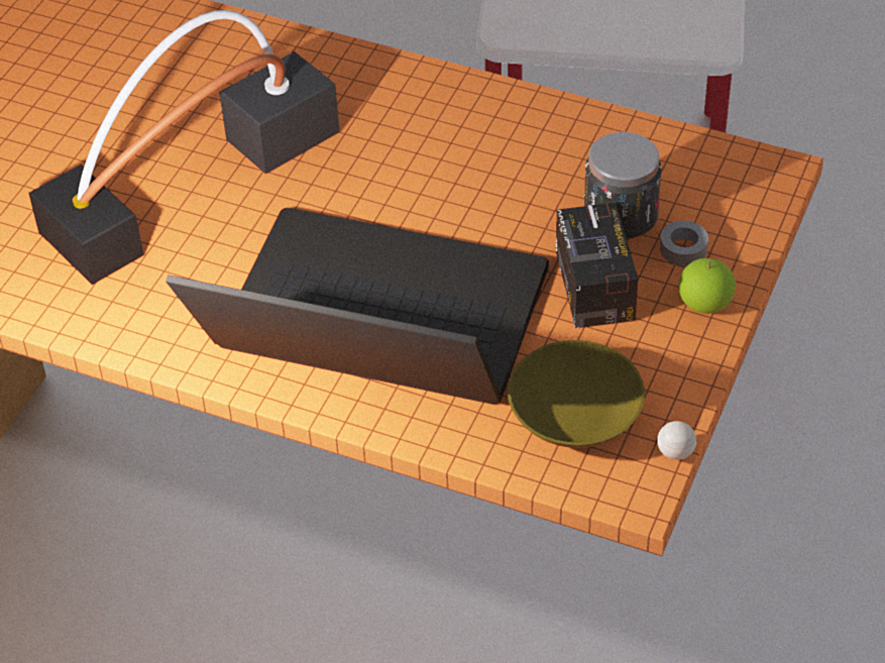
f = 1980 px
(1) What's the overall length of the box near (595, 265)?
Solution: It's about 0.14m long.
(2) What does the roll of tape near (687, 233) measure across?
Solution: I'd say 0.05m.
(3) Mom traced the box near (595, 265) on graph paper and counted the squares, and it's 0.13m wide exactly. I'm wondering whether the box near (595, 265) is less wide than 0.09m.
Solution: no
